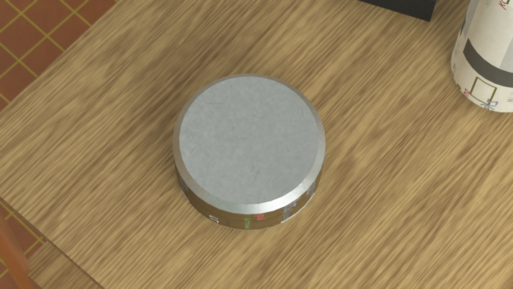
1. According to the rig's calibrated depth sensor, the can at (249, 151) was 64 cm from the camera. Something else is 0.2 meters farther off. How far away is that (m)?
0.84 meters
